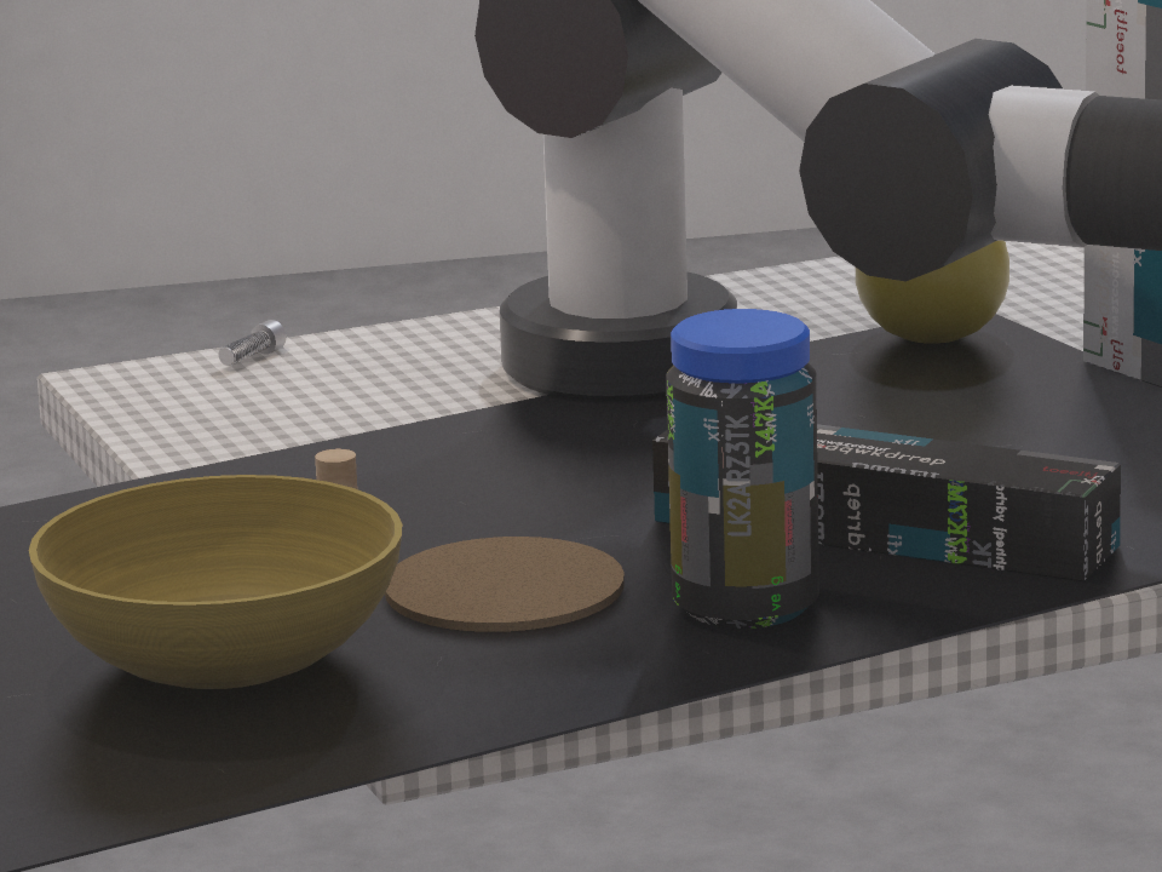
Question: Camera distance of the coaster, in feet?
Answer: 5.5

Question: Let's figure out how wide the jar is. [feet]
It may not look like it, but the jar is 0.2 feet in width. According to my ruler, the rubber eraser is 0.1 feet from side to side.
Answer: 0.2

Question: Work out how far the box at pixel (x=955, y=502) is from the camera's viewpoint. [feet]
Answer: 5.6

